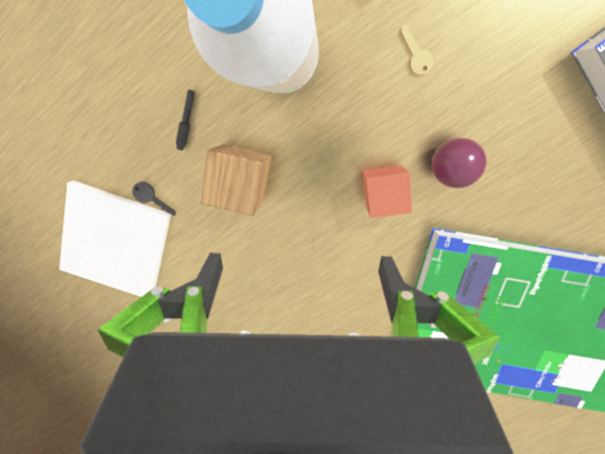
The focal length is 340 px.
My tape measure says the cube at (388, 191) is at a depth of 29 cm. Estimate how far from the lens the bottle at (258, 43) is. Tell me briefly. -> 15.8 cm.
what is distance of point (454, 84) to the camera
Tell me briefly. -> Depth: 29.1 cm.
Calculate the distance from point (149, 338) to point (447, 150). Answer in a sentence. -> It comes to 26.2 cm.
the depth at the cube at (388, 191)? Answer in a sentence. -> That's 29 cm.
